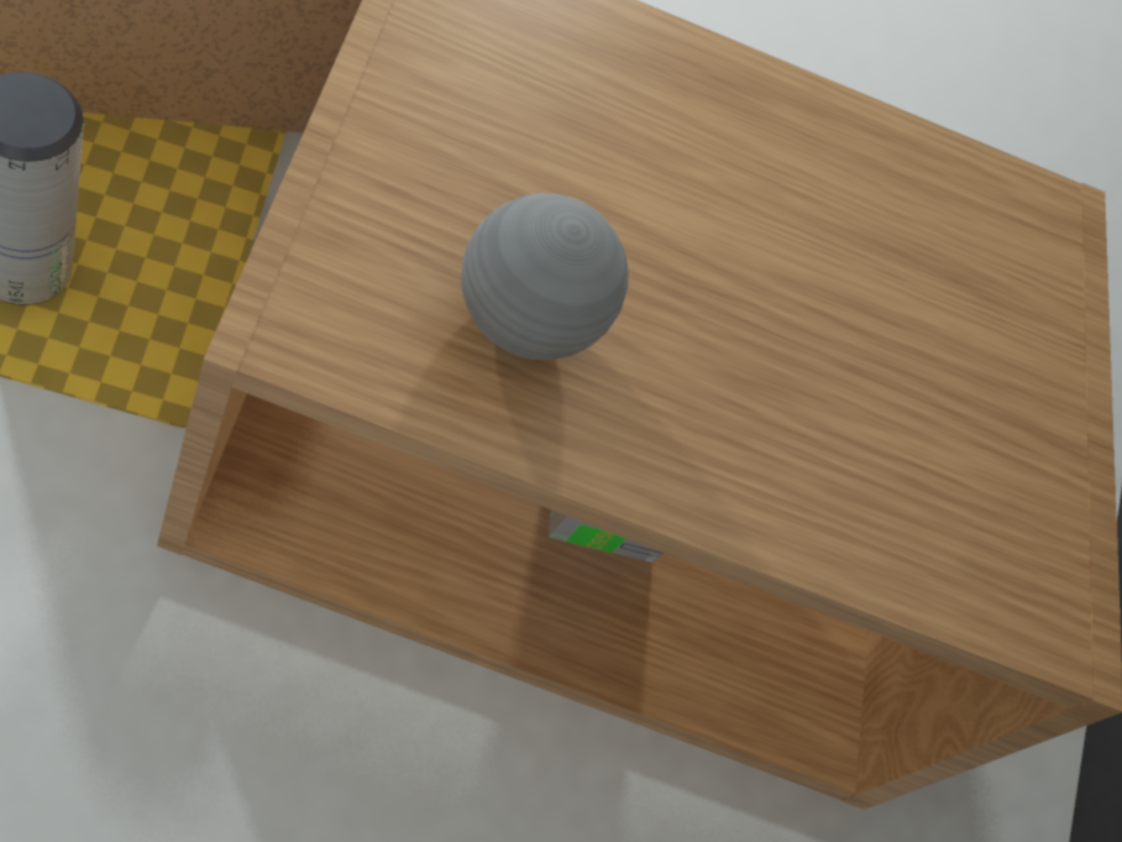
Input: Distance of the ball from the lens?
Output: roughly 49.2 cm
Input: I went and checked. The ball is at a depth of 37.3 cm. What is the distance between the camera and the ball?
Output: 37.3 cm
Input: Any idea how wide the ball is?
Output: roughly 4.9 cm
